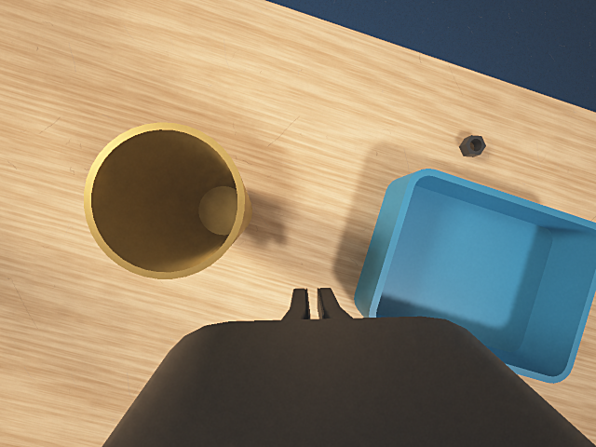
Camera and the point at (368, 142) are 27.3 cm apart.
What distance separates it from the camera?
It's 27.3 cm away.

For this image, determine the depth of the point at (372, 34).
116.1 cm from the camera.

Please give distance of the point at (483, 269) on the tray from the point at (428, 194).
10.5 cm

